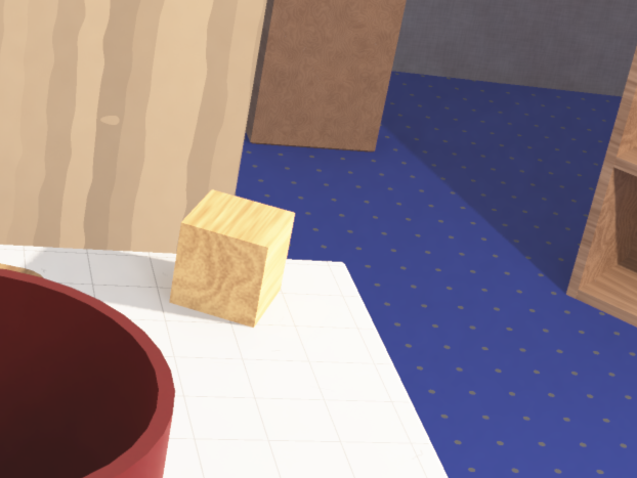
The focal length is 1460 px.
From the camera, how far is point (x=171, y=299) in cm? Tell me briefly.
It's about 51.9 cm away.

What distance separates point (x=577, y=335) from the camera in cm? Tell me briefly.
It's roughly 197.8 cm from the lens.

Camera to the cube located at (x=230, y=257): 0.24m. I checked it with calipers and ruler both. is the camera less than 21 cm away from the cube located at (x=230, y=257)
no

